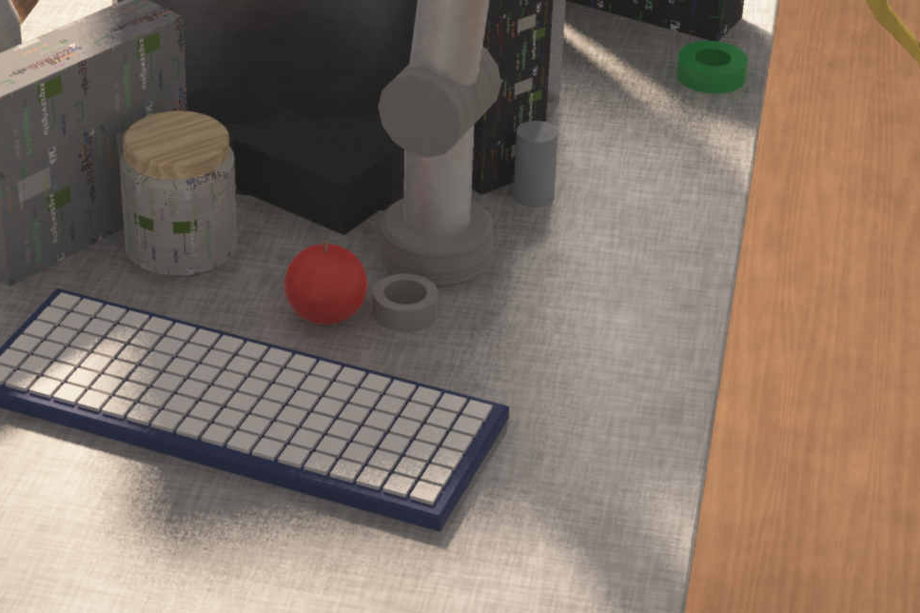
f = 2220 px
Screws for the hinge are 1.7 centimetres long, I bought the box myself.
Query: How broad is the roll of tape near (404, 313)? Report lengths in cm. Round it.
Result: Approximately 5 centimetres
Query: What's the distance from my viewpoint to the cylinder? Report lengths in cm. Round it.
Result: Approximately 175 centimetres
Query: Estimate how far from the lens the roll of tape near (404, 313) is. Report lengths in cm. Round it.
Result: Approximately 162 centimetres
